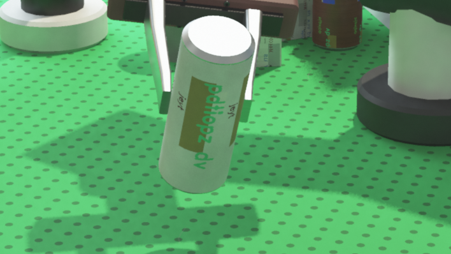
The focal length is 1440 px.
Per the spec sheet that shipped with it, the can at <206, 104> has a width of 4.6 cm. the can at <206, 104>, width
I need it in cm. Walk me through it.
Real size ~ 4.6 cm (as stated)
Answer: 4.6 cm
